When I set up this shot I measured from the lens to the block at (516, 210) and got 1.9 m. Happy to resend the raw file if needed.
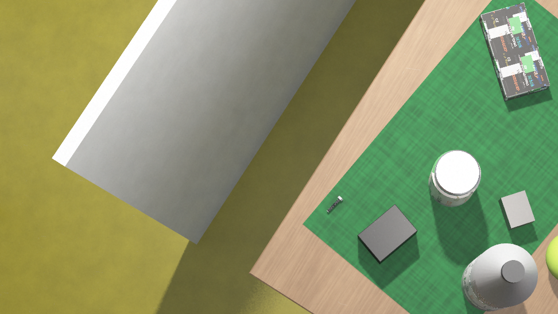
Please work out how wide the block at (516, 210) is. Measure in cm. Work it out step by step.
Depth = 190.0 cm, as given
Edges: (503, 215), (530, 205)
Size in pixels = √((530 − 503)² + (215 − 205)²) = 29 px
Focal length ≈ 1160 px
Actual size = depth × size in pixels ÷ focal length = 190.0 × 29 ÷ 1160 = 4.8 cm
